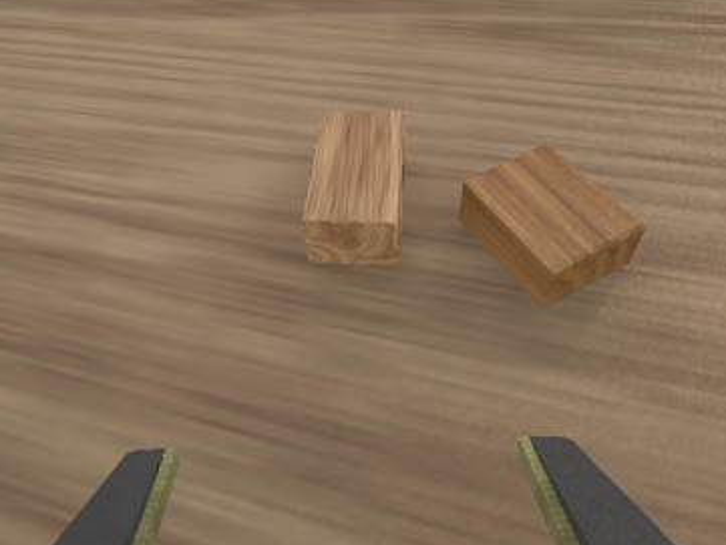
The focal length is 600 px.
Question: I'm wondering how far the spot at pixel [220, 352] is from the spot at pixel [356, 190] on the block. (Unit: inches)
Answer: ~2.9 inches

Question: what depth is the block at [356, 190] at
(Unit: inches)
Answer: ~8.4 inches

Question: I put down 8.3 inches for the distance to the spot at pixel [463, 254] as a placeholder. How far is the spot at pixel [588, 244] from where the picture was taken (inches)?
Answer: ~7.8 inches

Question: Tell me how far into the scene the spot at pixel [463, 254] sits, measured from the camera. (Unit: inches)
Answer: ~8.9 inches

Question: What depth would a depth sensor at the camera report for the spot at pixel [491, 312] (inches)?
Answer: ~8.3 inches

